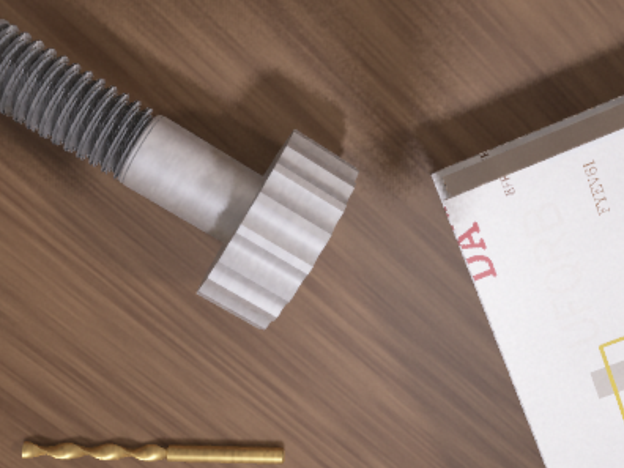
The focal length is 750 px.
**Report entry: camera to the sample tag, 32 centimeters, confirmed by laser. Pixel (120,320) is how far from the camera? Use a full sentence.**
Along the camera's viewing axis, pixel (120,320) is 18.2 centimeters out.

